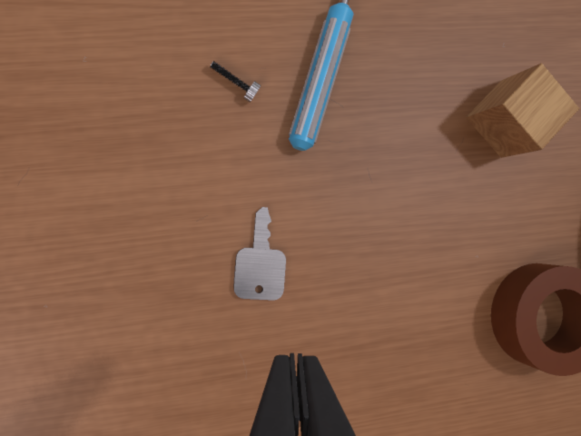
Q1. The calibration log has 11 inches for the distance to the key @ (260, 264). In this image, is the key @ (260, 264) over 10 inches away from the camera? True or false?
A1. True.

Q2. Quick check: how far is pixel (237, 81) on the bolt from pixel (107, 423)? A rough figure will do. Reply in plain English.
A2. Straight-line distance, pixel (237, 81) on the bolt to pixel (107, 423): 8 inches.

